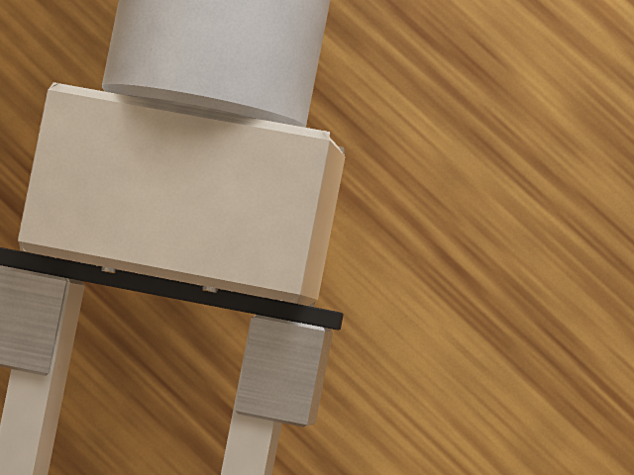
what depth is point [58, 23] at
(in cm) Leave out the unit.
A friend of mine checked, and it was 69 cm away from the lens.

69

